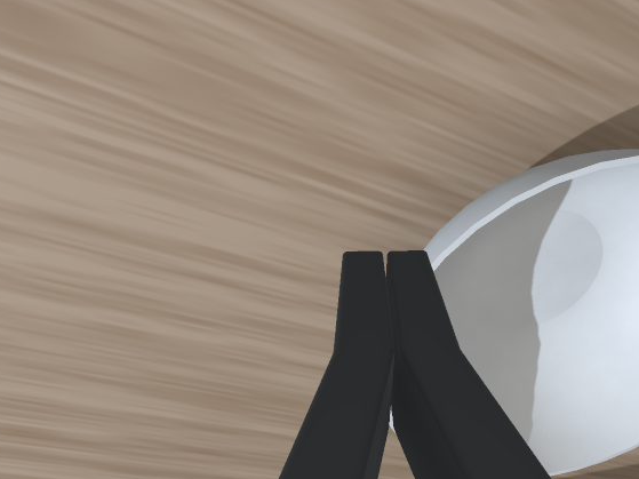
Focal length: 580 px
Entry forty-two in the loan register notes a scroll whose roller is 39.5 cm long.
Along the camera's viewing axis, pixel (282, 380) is 33.1 cm out.
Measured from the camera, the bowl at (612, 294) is 31.8 cm away.
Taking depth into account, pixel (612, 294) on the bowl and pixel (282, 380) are 19.4 cm apart.
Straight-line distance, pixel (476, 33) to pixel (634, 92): 8.6 cm.
